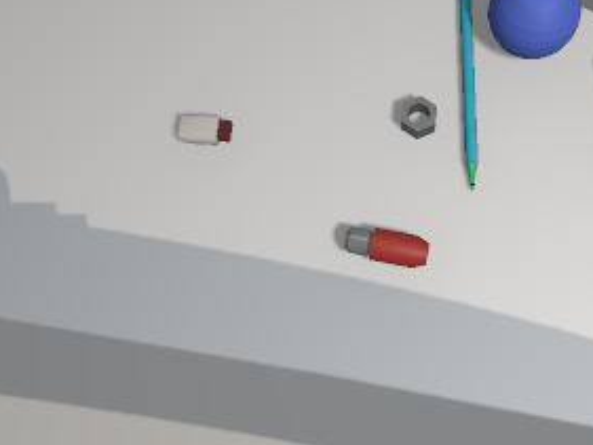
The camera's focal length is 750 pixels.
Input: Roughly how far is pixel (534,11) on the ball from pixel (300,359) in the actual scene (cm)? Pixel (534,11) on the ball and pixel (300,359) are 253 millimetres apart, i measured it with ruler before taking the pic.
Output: 25.3 centimeters
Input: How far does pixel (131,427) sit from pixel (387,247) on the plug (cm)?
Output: 18.1 centimeters
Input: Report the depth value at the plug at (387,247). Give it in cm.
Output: 44.2 centimeters
